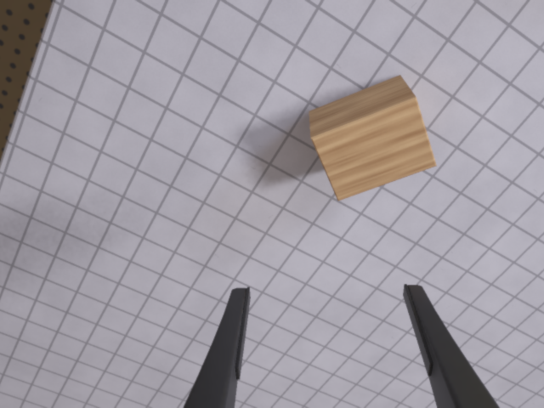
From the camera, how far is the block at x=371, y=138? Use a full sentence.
The camera sees the block at x=371, y=138 at a depth of 27.2cm.

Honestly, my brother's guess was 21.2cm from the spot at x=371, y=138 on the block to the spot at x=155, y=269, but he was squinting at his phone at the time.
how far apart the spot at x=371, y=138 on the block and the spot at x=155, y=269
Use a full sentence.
The straight-line distance between the spot at x=371, y=138 on the block and the spot at x=155, y=269 is 21.1cm.

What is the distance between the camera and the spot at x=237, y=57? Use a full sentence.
Along the camera's viewing axis, the spot at x=237, y=57 is 30.2cm out.

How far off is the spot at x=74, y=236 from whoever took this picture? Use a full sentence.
The spot at x=74, y=236 has a depth from the camera of 37.7cm.

